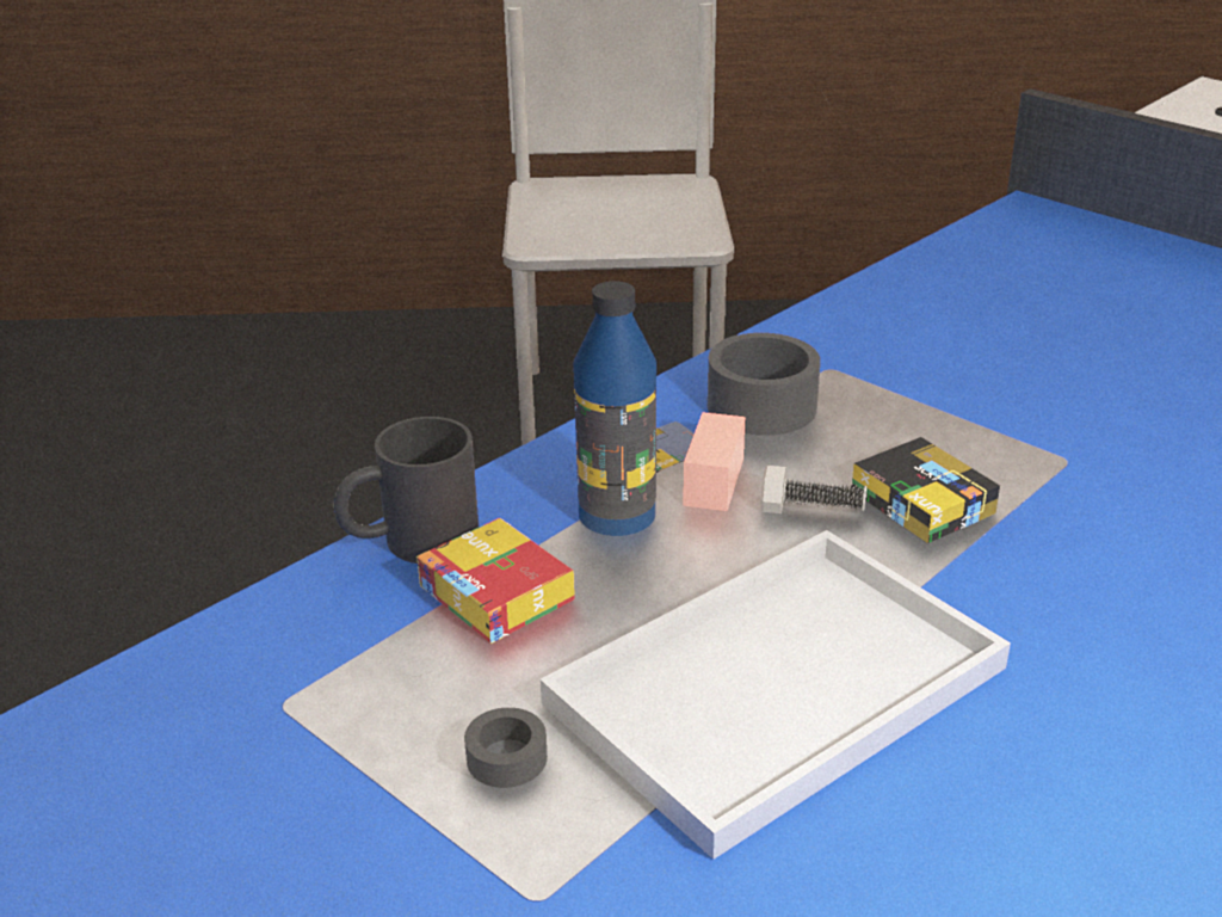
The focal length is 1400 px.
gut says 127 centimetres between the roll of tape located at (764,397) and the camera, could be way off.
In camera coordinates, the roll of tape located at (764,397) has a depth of 115 centimetres.
